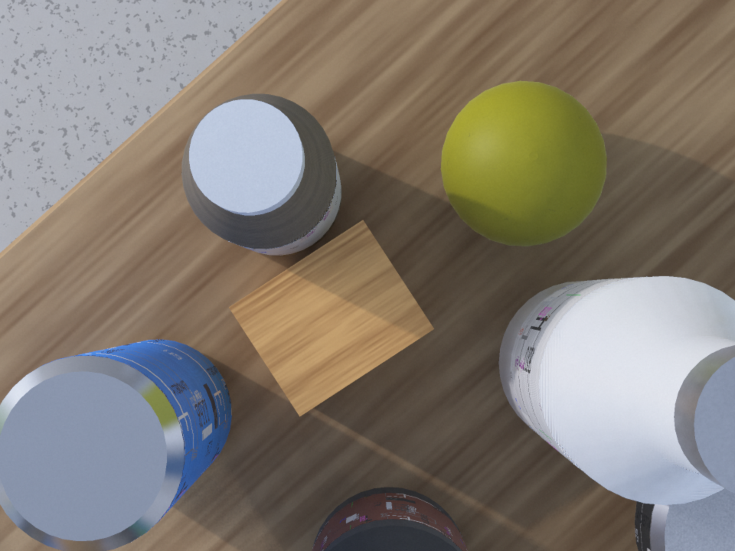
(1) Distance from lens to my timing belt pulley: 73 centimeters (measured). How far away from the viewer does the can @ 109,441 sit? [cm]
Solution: Roughly 35.5 centimeters.
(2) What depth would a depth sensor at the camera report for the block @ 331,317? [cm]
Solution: Roughly 44.1 centimeters.
